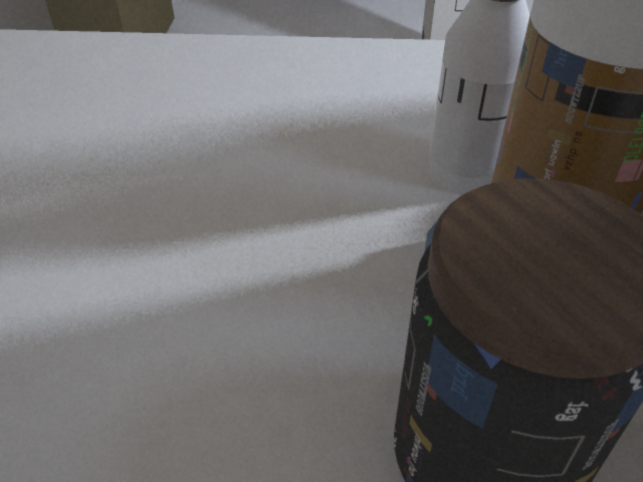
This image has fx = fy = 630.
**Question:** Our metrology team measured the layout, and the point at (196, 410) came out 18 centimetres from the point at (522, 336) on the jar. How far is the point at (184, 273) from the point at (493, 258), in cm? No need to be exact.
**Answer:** 22 centimetres.

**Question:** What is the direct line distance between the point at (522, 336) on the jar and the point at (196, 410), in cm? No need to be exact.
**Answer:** 18 centimetres.

